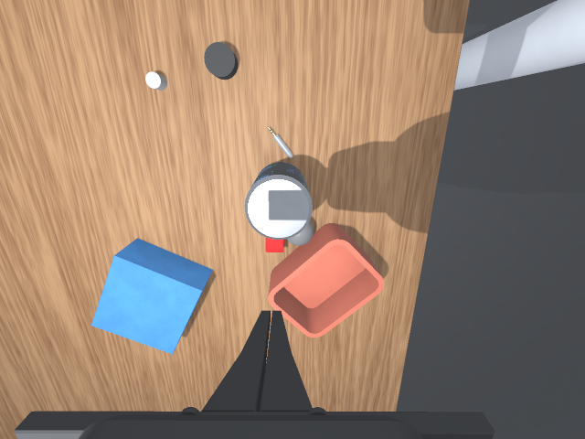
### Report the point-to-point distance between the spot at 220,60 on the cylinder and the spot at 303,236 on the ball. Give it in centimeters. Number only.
24.1

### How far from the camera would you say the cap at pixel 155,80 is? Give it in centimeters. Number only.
32.5

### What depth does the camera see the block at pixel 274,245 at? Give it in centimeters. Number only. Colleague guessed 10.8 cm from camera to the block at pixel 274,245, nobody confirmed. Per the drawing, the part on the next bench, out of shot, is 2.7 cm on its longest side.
39.2

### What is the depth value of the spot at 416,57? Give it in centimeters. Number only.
33.8

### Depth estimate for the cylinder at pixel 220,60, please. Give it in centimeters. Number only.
31.6

